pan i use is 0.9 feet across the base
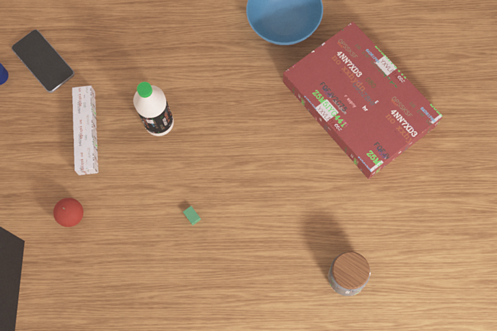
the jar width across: 0.3 feet
